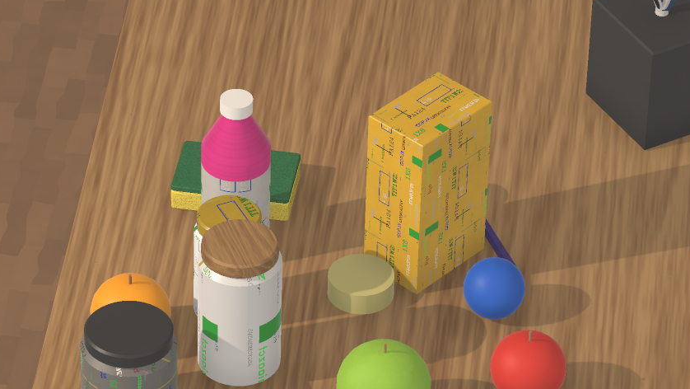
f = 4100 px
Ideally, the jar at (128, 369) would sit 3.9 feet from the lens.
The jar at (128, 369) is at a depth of 11.7 feet.
